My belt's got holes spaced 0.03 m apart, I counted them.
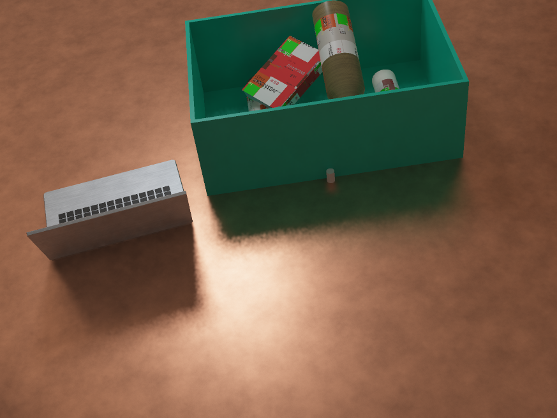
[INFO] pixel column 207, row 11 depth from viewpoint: 2.47 m
